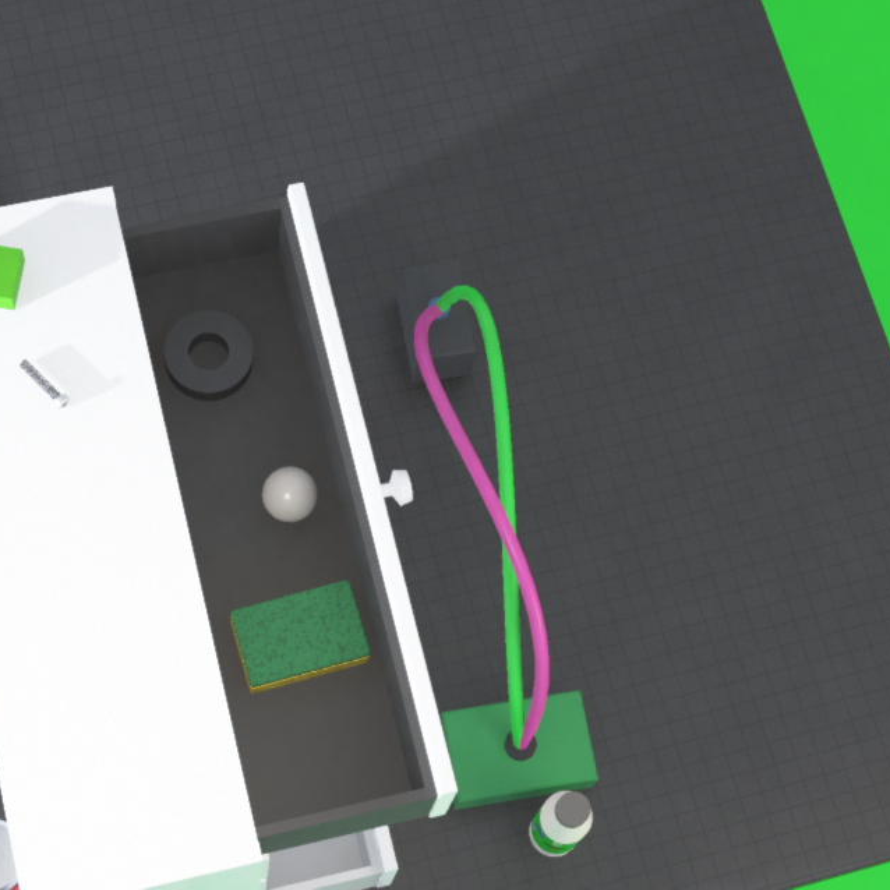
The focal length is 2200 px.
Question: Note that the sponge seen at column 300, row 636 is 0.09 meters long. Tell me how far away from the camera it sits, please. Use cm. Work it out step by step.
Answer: Physical size = 9.0 cm, as given
Endpoints: (239, 653), (360, 619)
Size in pixels = sqrt((360 - 239)^2 + (653 - 619)^2) = 126 px
Depth = focal length * physical size / size in pixels = 2200 * 9.0 / 126 = 157.1 cm
